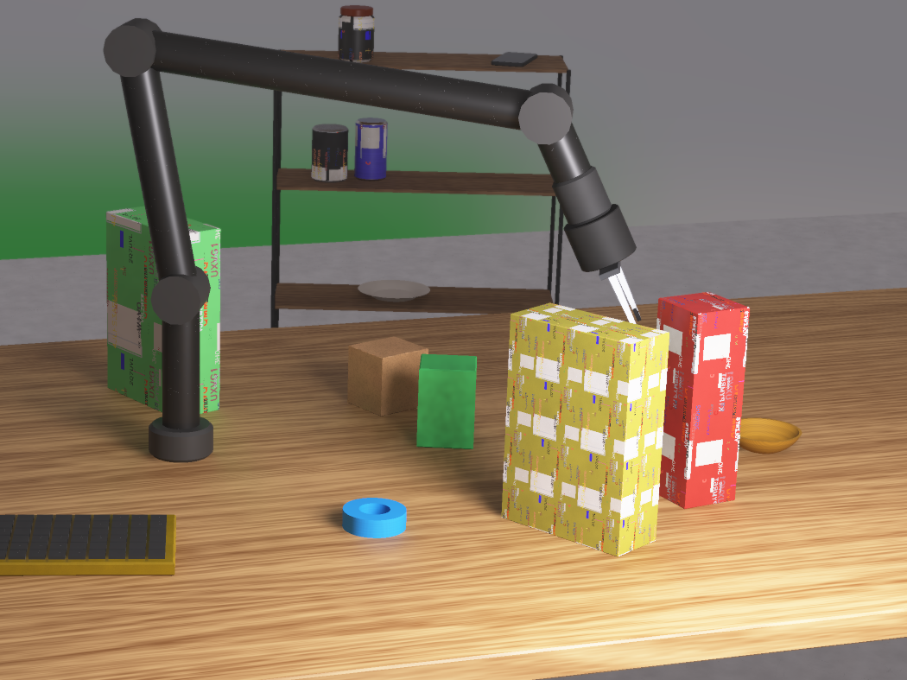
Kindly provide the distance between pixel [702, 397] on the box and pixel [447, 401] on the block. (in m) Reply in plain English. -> roughly 0.3 m
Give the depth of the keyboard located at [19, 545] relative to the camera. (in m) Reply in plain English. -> 2 m or so.
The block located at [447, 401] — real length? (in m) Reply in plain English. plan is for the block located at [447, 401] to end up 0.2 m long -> My estimate is 0.1 m.
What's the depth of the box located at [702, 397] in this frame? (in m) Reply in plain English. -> Its depth is about 2.2 m.
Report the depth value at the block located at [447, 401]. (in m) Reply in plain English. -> Looks like 2.4 m.
